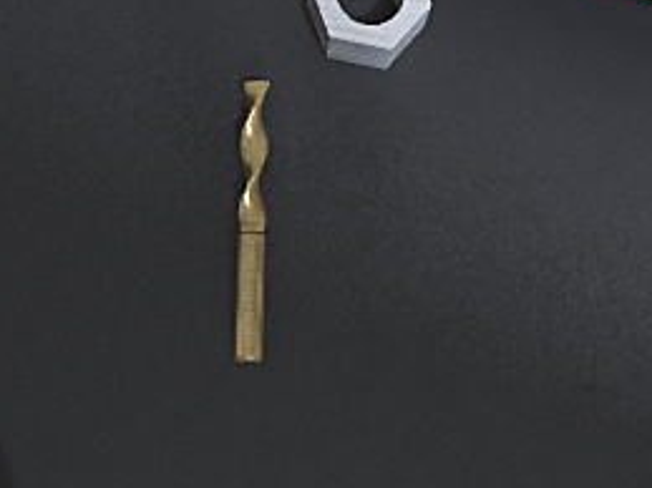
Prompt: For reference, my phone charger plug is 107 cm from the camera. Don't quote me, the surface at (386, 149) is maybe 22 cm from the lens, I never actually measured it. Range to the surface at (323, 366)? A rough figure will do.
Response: Seen from the camera, the surface at (323, 366) lies at a depth of 26 cm.

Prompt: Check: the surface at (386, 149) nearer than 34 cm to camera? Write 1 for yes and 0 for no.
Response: 1

